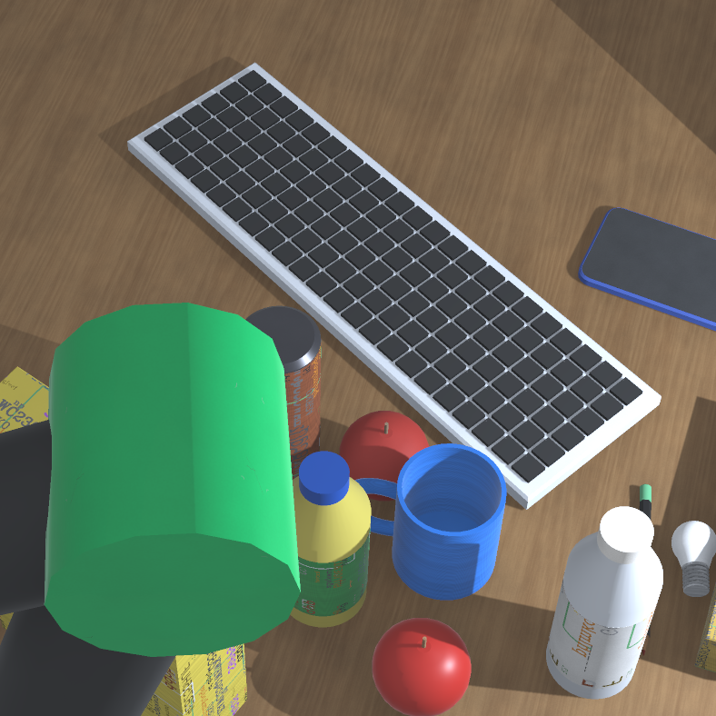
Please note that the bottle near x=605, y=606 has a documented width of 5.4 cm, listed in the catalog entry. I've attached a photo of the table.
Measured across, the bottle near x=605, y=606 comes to 5.4 cm.
